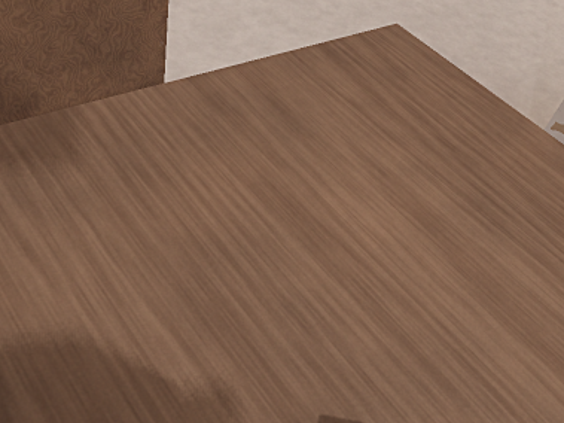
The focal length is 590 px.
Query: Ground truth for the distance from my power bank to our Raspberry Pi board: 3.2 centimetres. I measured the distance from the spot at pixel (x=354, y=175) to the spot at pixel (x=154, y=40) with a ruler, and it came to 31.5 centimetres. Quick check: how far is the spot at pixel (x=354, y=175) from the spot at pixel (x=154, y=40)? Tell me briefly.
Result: It comes to 31.5 centimetres.
